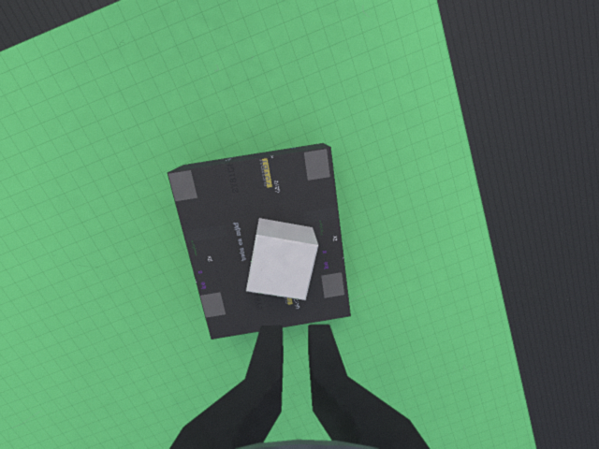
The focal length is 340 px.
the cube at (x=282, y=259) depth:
19 cm
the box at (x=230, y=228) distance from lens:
21.9 cm
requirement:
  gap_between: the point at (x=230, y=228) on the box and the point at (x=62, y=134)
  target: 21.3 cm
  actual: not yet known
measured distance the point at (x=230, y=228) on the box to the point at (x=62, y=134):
13.4 cm
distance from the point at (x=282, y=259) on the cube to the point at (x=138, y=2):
18.3 cm
